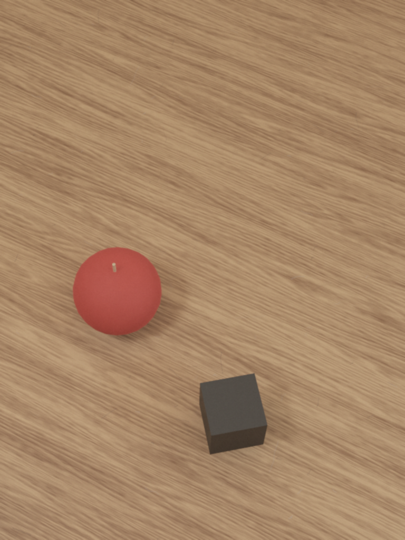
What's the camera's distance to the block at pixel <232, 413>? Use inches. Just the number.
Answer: 27.7
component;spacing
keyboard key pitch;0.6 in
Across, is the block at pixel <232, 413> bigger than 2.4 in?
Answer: No.
